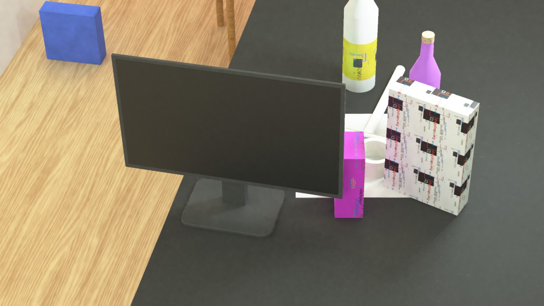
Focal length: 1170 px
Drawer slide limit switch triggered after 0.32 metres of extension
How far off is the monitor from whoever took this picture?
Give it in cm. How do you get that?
Physical size ≈ 52.0 cm
Opposite edges: (121, 137), (343, 166)
Apparent size = sqrt((343 - 121)^2 + (166 - 137)^2) = 224 px
Depth = focal length * physical size / apparent size = 1170 * 52.0 / 224 = 271.6 cm
